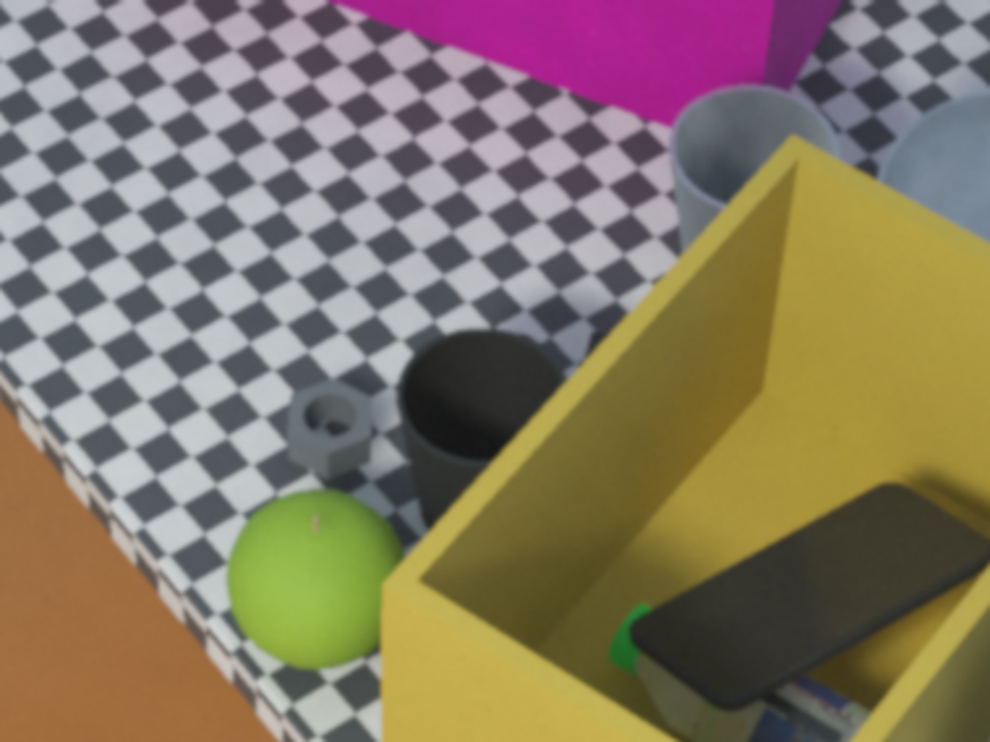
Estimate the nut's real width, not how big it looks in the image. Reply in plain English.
That'd be about 0.04 m.
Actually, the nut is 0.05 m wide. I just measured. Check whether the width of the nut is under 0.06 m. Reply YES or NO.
YES
